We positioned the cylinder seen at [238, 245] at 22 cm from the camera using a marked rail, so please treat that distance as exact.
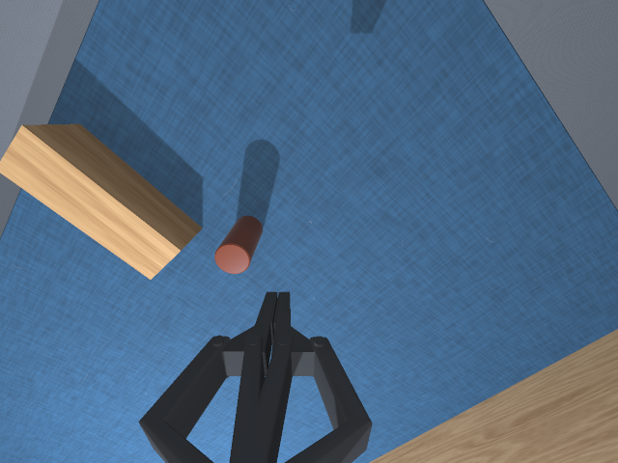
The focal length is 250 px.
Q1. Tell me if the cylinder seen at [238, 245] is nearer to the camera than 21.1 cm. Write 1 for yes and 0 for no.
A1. 0

